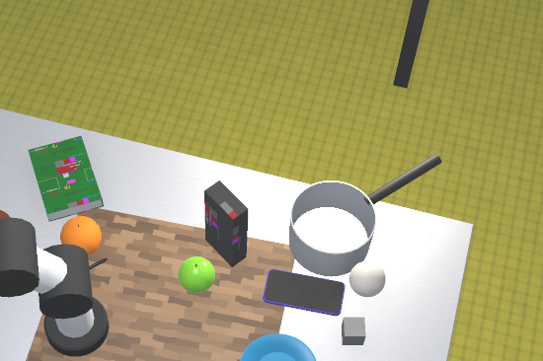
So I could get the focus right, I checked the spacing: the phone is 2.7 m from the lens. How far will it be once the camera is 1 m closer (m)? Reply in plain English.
That comes to 1.7 m.
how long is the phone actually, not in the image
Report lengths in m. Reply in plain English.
The longest visible dimension of the phone is 0.21 m.
